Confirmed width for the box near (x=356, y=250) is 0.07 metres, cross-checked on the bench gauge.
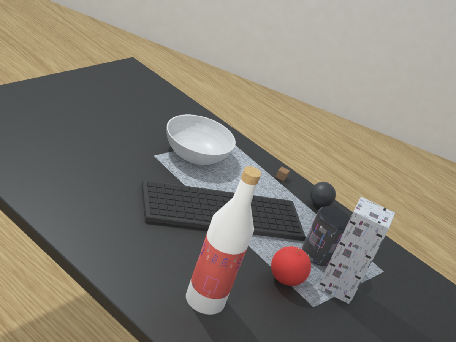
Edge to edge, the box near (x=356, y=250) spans 0.07 metres.
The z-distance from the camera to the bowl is 1.78 metres.
